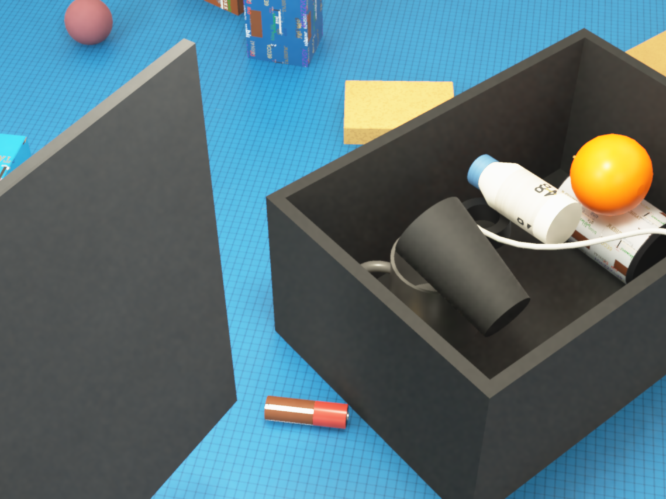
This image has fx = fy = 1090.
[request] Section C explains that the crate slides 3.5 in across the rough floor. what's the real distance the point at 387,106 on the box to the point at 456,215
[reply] 13.2 in
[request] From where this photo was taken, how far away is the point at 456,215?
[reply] 35.2 in
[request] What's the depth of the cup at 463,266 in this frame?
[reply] 34.6 in
